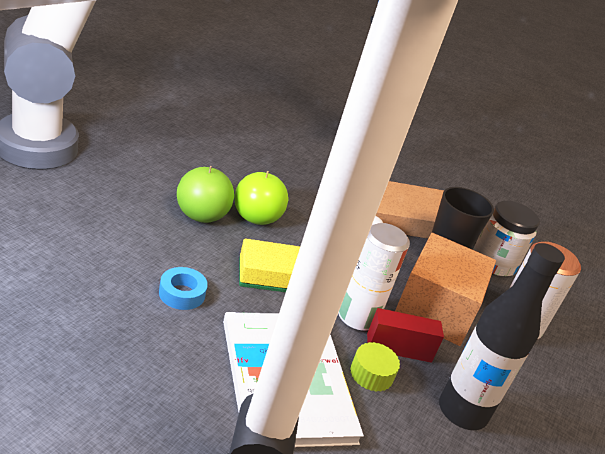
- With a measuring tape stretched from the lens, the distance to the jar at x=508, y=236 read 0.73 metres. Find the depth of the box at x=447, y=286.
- about 0.63 metres
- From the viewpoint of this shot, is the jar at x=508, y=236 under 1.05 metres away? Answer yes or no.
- yes
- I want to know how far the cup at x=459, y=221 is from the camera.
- about 0.7 metres
